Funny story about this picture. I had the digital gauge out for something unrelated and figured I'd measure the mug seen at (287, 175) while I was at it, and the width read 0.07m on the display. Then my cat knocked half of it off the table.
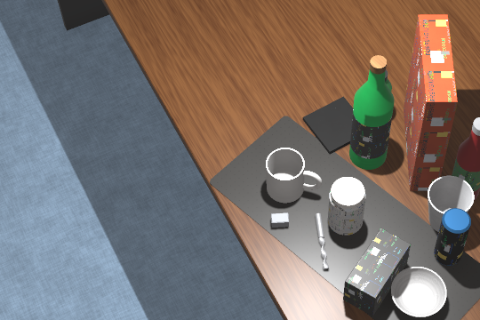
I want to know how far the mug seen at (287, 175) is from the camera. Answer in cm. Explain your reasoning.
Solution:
True size = 7.0 cm (as stated)
Edges: (266, 184), (304, 164)
Size in the image = √((304 − 266)² + (184 − 164)²) = 43 px
Focal length ≈ 1060 px
Depth = focal length × true size ÷ size in the image = 1060 × 7.0 ÷ 43 = 172.6 cm
